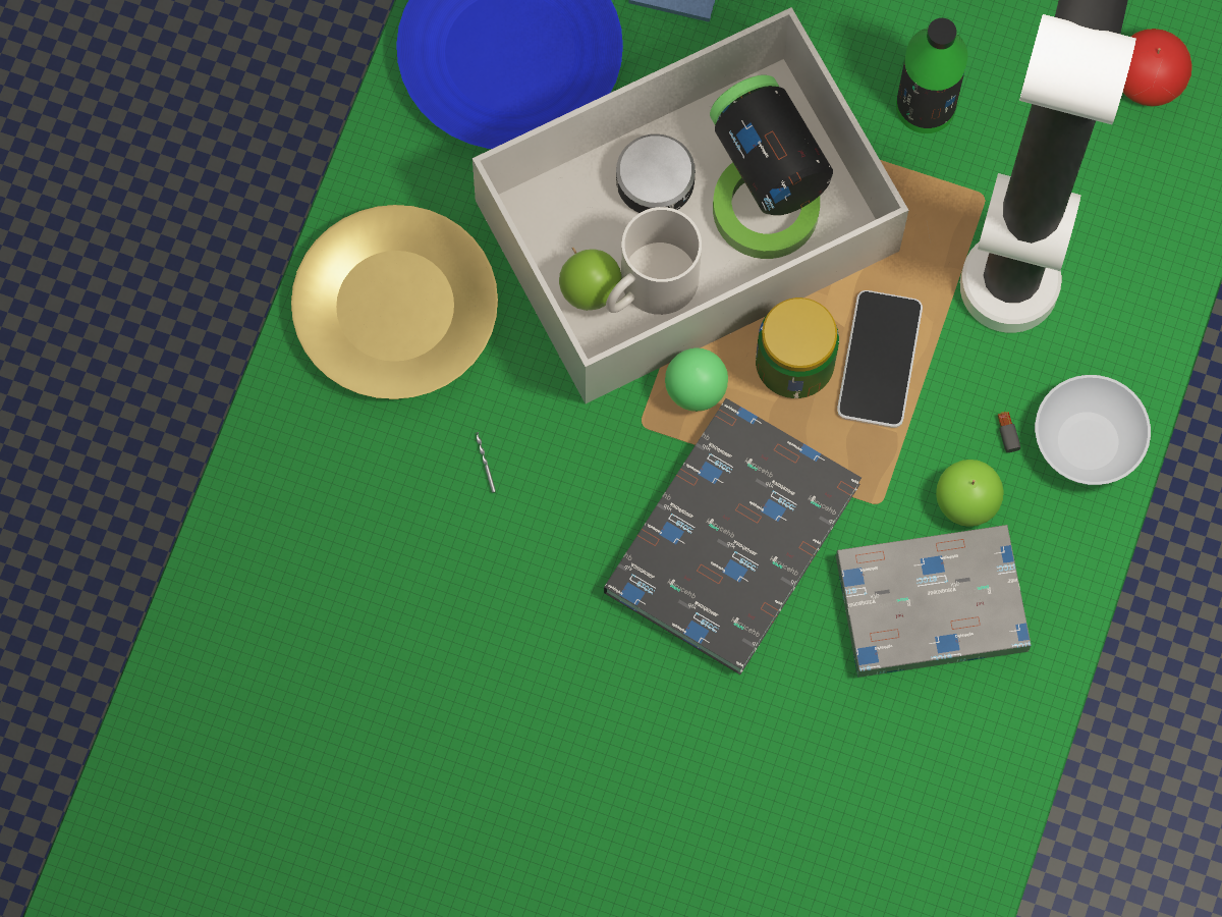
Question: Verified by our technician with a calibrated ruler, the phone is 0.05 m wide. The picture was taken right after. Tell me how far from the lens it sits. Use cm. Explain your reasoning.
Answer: Actual size ~ 5.0 cm (your figure)
Opposite edges: (848, 353), (912, 364)
Size in pixels = sqrt((912 - 848)**2 + (364 - 353)**2) = 65 px
Focal length ~ 3740 px
Distance = focal length * actual size / size in pixels = 3740 * 5.0 / 65 = 287.7 cm
